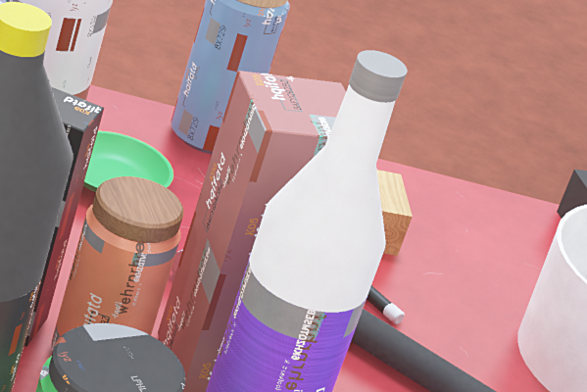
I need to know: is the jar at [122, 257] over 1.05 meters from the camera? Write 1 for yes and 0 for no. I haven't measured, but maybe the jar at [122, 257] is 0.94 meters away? 1
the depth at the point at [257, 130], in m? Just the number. 1.25
